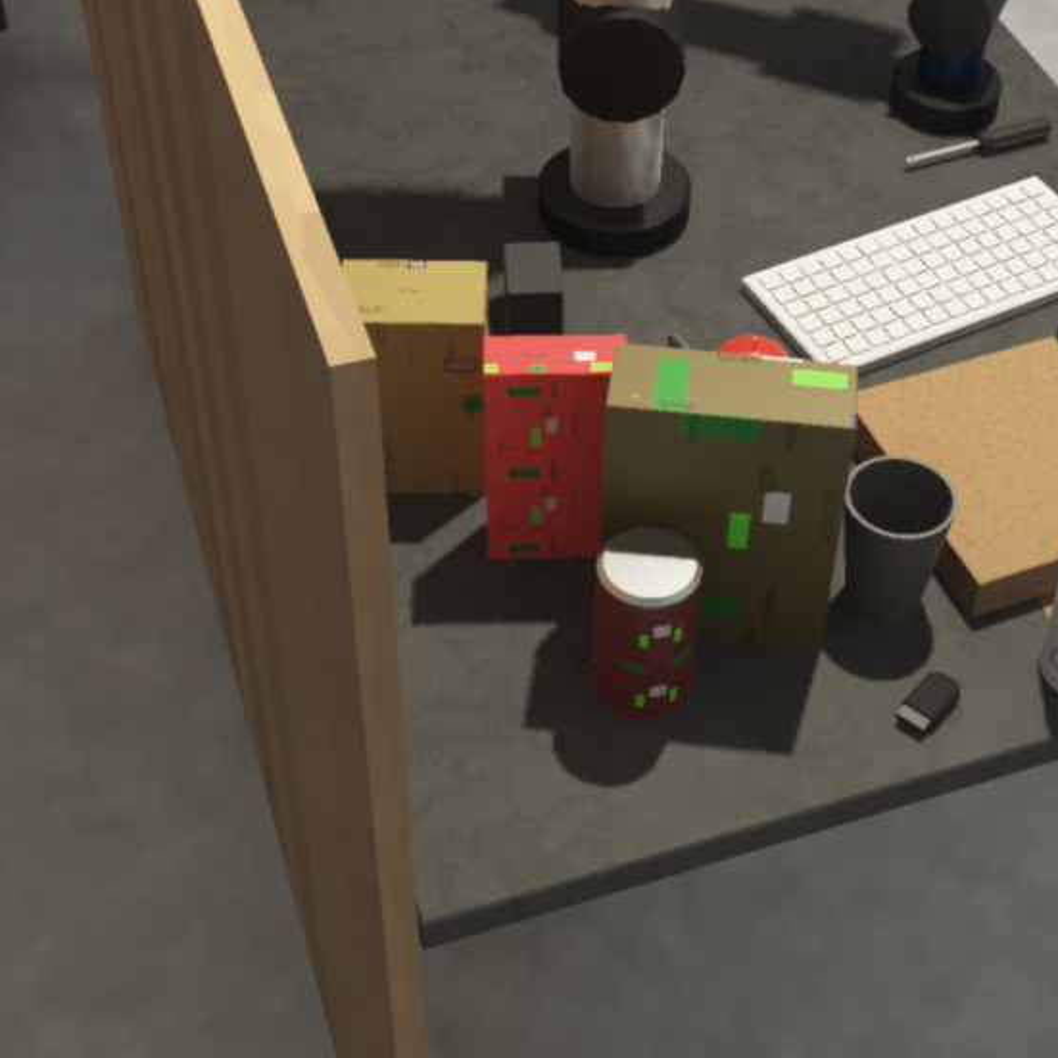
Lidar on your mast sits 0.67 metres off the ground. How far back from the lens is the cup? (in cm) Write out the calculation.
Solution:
Physical size ≈ 11.2 cm
Endpoints: (901, 457), (901, 621)
Size in pixels = 621 − 457 = 164 px
Focal length ≈ 1950 px
Depth = focal length × physical size ÷ size in pixels = 1950 × 11.2 ÷ 164 = 133.2 cm
